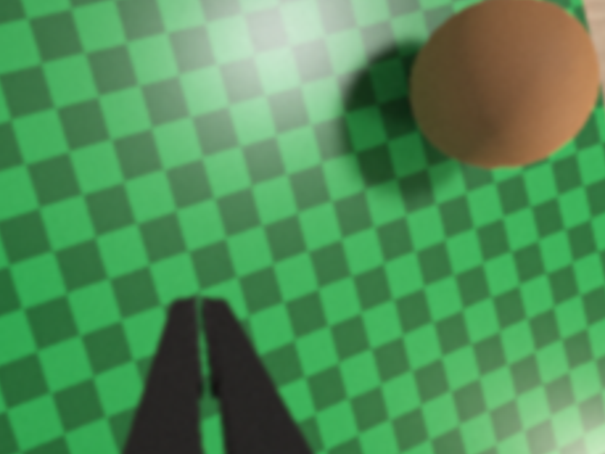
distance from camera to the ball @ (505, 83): 0.254 m
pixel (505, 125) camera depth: 0.26 m
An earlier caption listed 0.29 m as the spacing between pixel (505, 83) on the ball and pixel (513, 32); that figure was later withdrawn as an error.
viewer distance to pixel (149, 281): 0.252 m
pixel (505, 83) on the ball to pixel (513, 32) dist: 0.018 m
